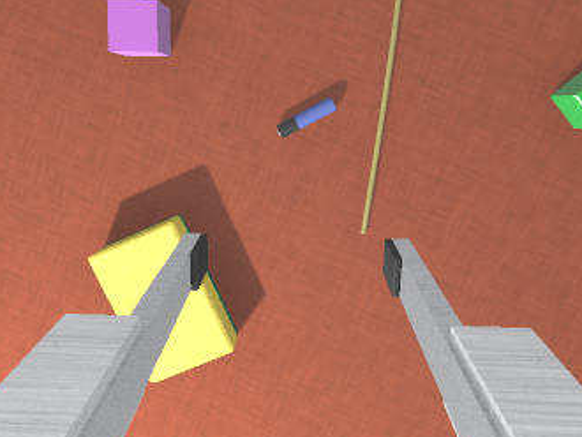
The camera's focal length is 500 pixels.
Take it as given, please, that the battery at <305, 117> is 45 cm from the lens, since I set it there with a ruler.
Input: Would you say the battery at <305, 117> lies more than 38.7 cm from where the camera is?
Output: yes
